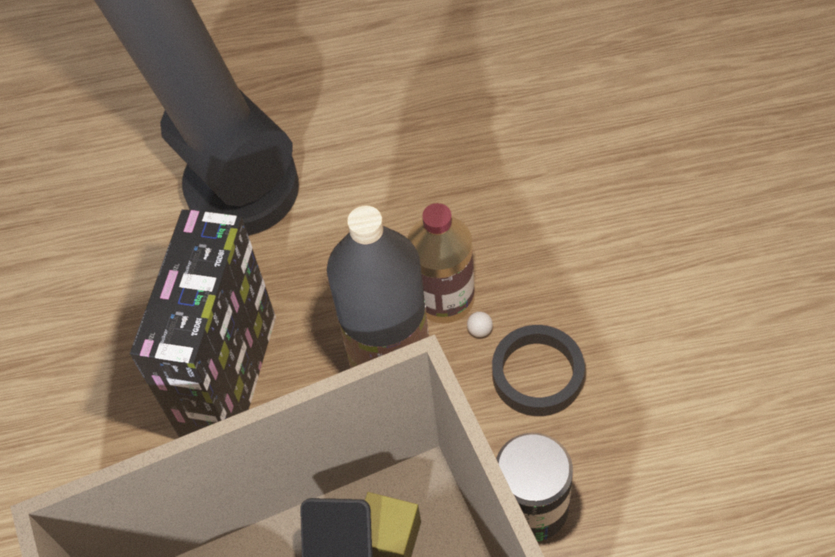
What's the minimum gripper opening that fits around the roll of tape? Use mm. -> 96 mm
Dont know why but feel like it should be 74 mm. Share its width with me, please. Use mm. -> 96 mm
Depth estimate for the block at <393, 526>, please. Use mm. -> 1155 mm
